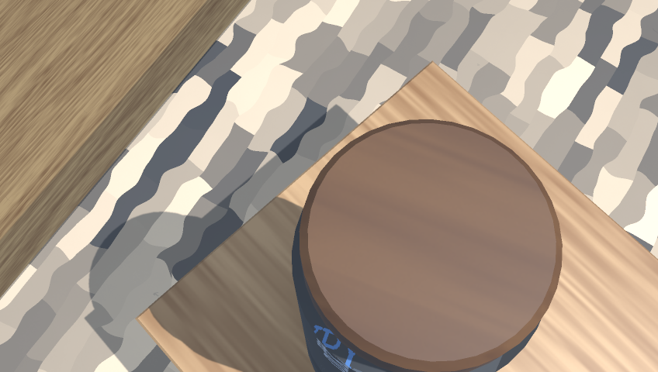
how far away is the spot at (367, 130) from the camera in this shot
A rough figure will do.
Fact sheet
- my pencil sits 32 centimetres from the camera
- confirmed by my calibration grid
about 33 centimetres
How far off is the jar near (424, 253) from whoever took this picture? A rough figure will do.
about 16 centimetres
